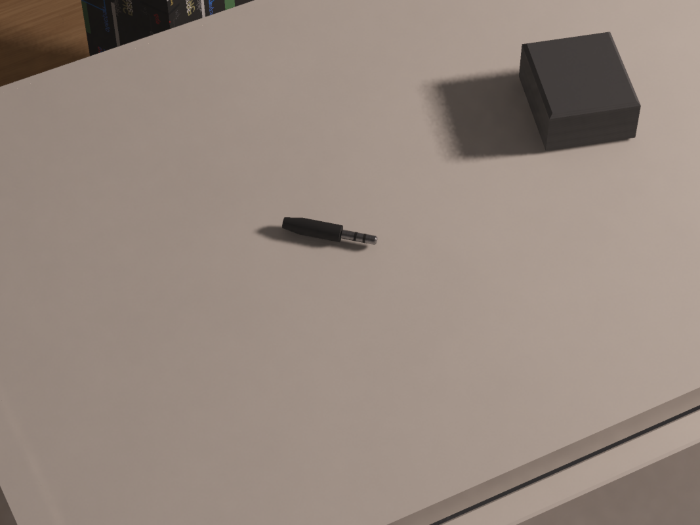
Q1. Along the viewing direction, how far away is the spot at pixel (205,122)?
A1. 72.4 cm

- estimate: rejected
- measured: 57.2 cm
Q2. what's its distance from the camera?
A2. 57.2 cm

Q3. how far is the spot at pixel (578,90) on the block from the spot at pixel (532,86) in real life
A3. 1.7 cm

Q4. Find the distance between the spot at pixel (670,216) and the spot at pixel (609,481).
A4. 9.1 cm

